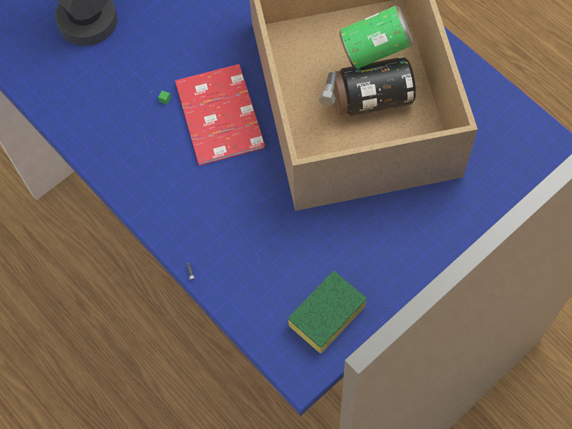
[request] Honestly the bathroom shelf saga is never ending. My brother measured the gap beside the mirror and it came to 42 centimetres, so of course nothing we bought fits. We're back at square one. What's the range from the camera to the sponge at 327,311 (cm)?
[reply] 159 centimetres
